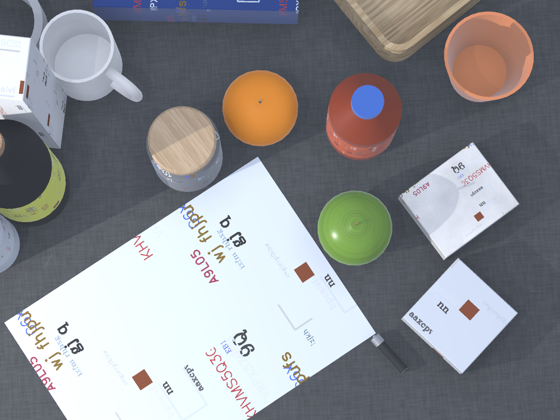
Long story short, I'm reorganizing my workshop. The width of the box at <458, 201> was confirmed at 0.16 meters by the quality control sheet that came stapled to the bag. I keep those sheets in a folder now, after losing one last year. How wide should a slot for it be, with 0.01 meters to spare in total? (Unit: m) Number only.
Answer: 0.17
